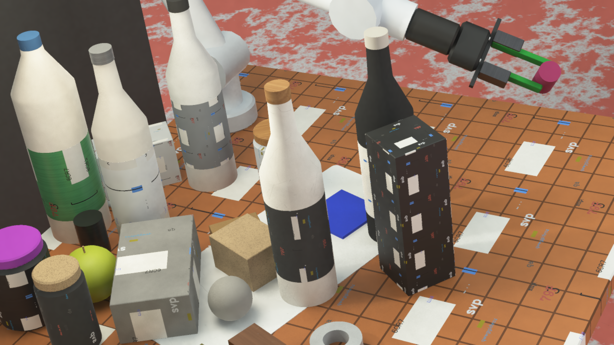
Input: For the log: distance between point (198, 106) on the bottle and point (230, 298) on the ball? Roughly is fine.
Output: 1 foot
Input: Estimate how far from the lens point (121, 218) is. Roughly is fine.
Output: 5 feet
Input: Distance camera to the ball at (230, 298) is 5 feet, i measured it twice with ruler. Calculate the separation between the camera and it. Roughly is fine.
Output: 5 feet
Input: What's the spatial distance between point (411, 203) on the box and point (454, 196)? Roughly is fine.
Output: 1 foot
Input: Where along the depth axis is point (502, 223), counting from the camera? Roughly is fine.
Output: 6 feet
